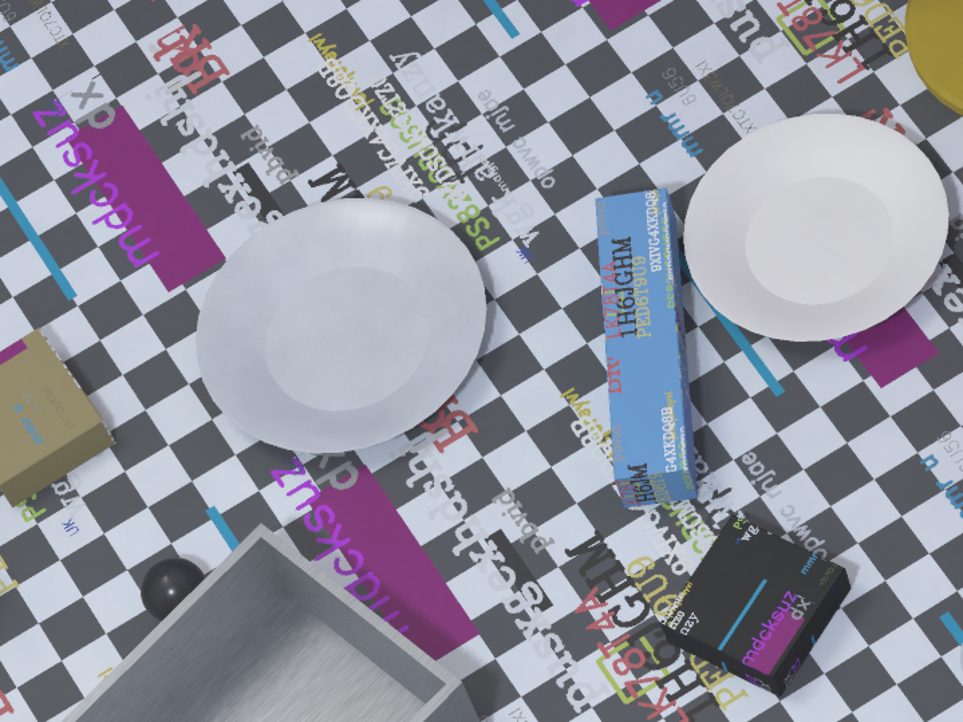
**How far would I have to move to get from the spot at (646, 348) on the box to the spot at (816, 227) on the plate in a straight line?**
approx. 0.14 m

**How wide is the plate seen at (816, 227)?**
approx. 0.16 m

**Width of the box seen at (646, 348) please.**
approx. 0.05 m

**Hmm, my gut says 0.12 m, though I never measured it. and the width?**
approx. 0.05 m

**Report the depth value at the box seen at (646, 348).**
approx. 2.87 m

